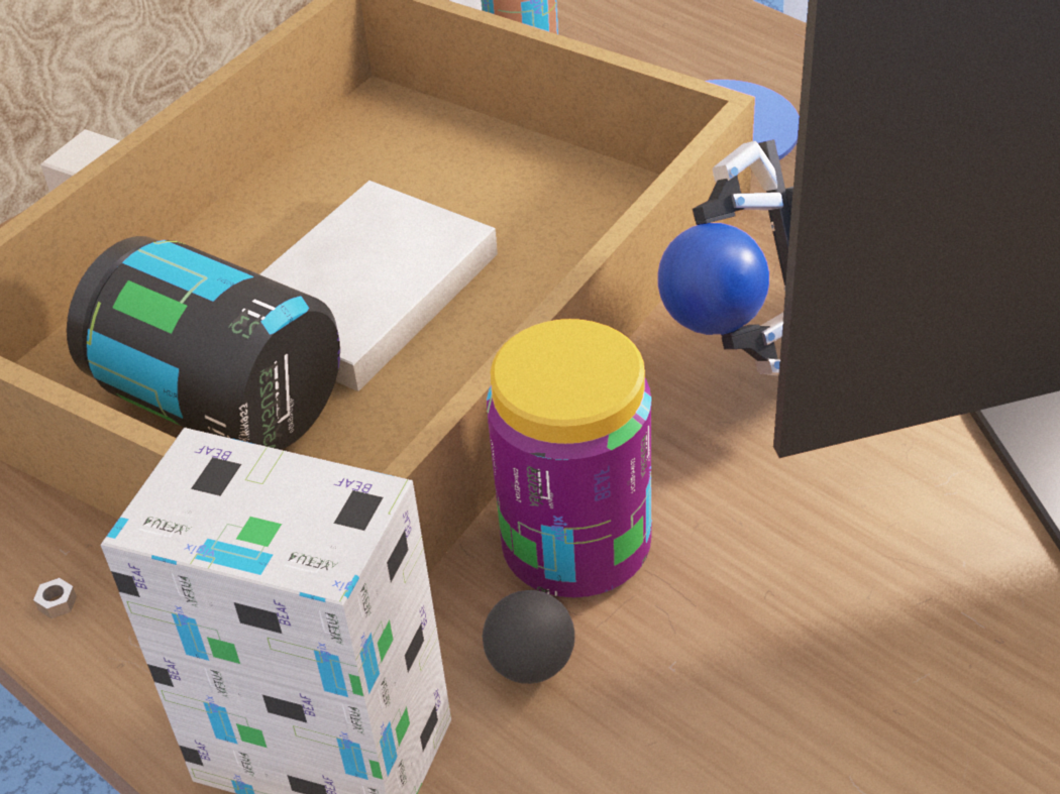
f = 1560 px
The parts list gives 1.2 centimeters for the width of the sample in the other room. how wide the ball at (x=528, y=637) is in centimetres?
4.2
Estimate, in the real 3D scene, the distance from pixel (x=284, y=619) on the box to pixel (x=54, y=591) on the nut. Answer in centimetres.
24.5
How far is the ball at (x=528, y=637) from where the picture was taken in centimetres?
70.1
